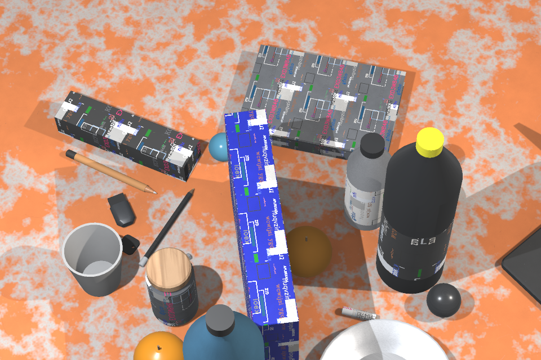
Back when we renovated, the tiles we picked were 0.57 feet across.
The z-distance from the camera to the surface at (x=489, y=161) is 6 feet.
